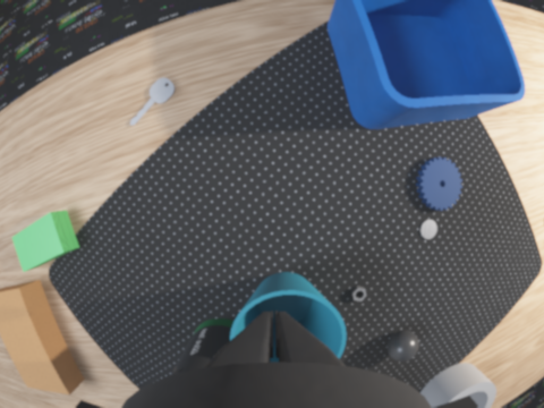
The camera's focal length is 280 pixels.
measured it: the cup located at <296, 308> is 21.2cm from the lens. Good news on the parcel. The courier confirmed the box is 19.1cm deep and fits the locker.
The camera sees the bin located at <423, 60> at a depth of 19.9cm.
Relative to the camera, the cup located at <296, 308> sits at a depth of 21.2cm.
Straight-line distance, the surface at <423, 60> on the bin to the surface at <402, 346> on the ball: 24.7cm.
